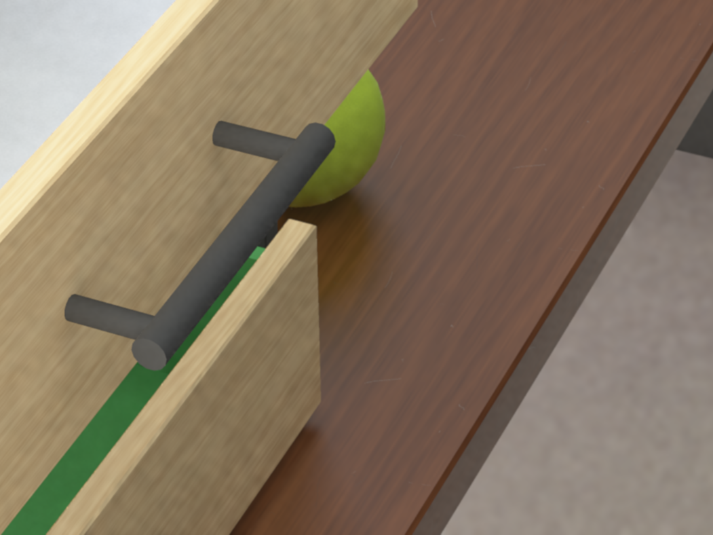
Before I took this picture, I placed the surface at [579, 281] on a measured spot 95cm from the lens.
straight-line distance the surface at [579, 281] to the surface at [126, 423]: 18.4cm.
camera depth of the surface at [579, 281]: 95cm.
